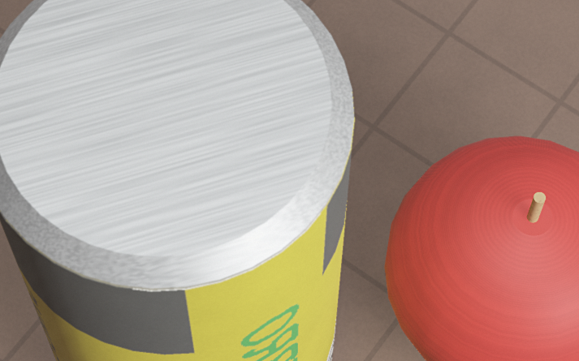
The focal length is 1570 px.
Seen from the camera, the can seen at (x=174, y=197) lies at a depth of 0.262 meters.
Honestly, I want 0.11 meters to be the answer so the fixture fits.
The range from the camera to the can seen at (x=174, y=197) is 0.262 meters.
